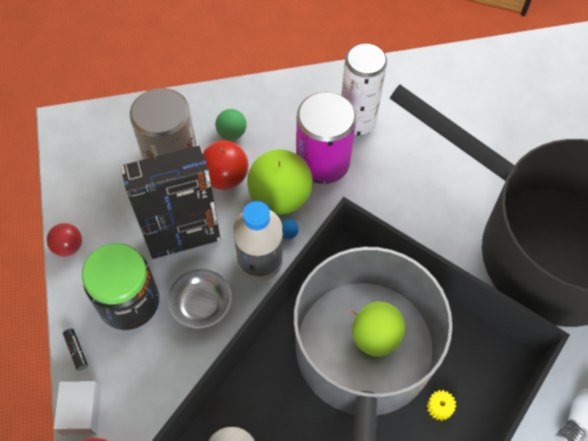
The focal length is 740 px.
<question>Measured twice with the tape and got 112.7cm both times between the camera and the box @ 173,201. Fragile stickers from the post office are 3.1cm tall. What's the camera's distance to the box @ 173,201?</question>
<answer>112.7cm</answer>
